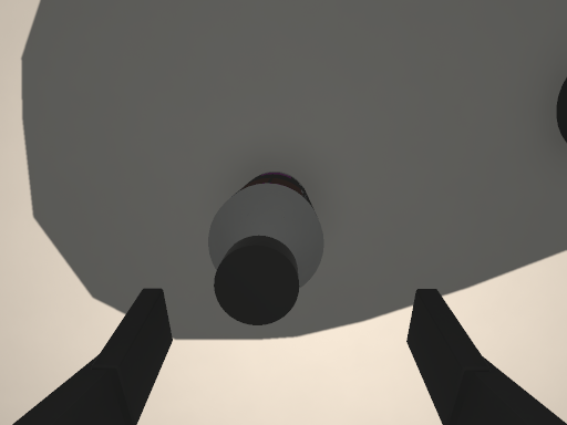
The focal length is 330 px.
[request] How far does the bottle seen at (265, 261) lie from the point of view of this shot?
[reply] 113 millimetres
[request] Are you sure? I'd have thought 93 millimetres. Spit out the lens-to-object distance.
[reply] 113 millimetres
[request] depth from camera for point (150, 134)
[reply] 272 millimetres
